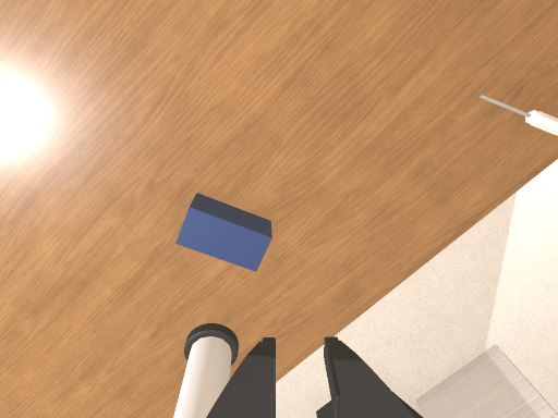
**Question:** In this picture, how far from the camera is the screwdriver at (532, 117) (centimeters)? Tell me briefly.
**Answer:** The distance from the camera to the screwdriver at (532, 117) is 48.5 centimeters.

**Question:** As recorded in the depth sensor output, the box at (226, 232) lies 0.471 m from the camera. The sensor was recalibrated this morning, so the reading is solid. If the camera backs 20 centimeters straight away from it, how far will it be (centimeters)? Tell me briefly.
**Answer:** It works out to 67.1 centimeters.

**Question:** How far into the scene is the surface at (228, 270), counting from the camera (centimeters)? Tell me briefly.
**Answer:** The depth of the surface at (228, 270) is 56 centimeters.

